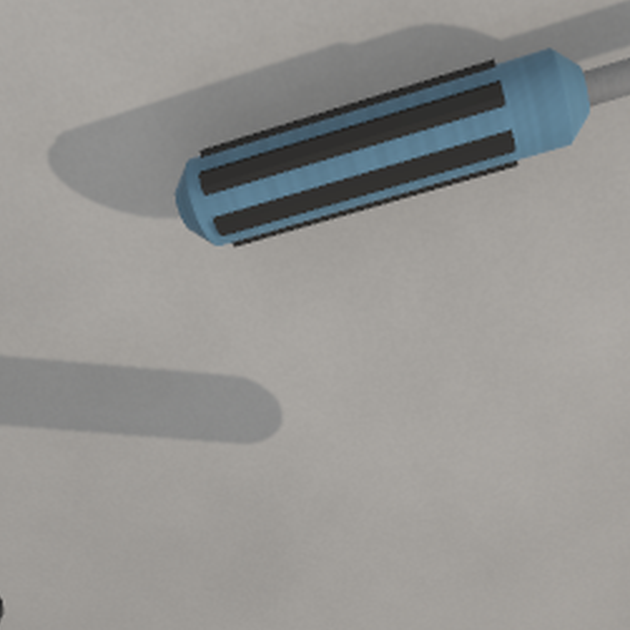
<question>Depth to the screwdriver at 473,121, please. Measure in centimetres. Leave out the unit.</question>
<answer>11</answer>
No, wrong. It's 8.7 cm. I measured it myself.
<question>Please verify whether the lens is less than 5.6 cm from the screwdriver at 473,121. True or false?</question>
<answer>False.</answer>
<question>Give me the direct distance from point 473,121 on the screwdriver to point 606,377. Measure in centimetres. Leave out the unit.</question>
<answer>3.9</answer>
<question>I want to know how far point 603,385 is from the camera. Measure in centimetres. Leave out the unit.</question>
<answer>10.8</answer>
